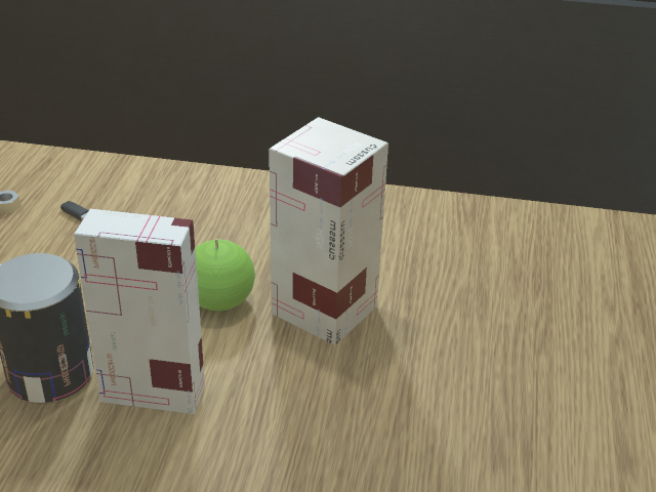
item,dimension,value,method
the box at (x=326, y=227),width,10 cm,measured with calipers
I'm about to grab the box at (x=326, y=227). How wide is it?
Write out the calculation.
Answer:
Real size ≈ 10.0 cm (given)
There's nothing to calculate: the width is 10.0 cm.
